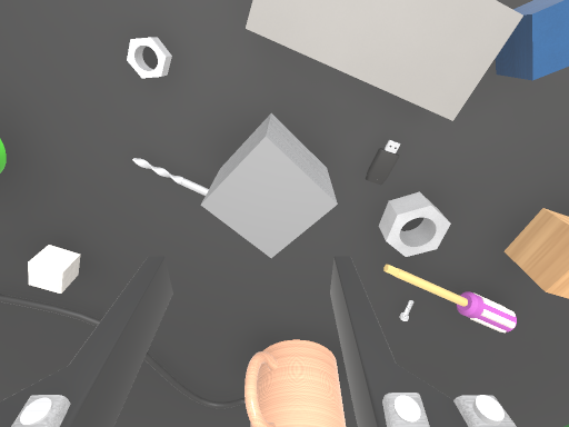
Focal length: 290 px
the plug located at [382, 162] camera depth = 0.194 meters
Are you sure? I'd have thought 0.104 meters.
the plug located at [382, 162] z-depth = 0.194 meters
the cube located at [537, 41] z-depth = 0.138 meters
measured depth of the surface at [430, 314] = 0.276 meters
